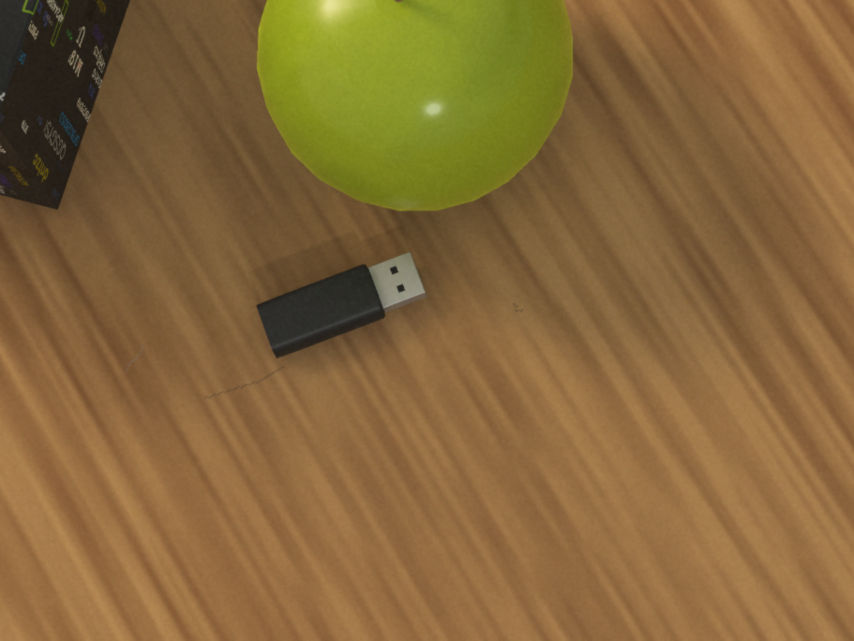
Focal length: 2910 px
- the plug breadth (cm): 1.5
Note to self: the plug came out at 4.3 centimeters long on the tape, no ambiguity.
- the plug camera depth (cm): 76.1
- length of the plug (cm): 4.3
